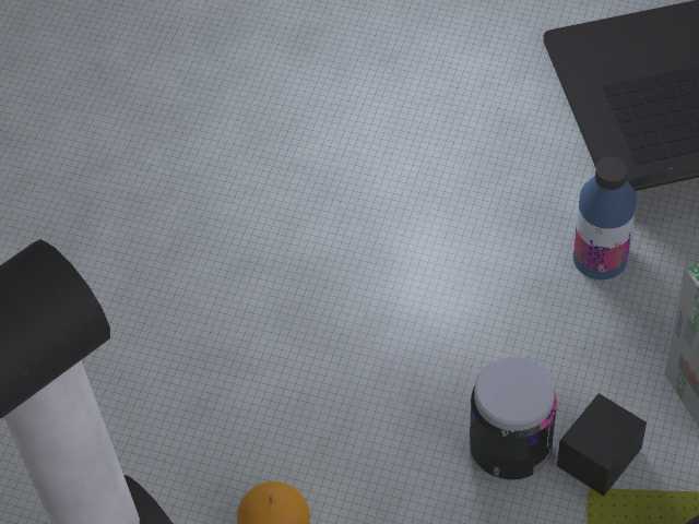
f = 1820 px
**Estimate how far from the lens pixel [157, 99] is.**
1.97 meters

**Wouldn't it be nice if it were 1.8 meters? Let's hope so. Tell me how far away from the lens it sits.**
1.97 meters

